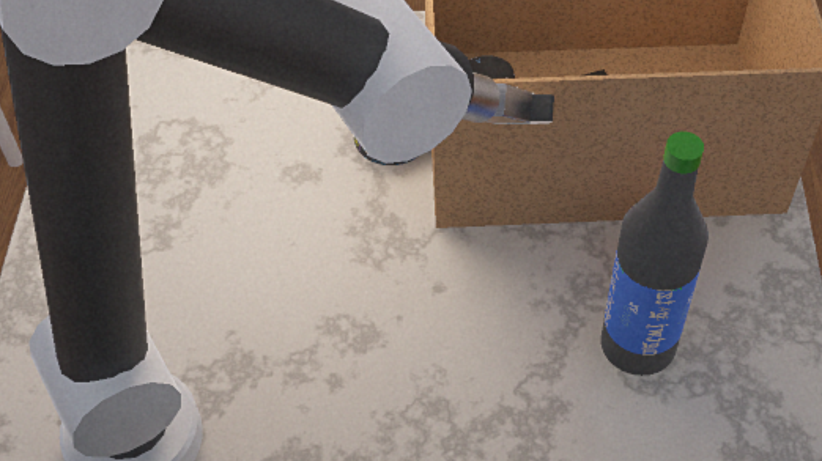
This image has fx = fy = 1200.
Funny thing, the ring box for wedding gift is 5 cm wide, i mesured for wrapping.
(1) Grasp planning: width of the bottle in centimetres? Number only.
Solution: 7.3
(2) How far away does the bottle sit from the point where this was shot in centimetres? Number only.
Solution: 102.2
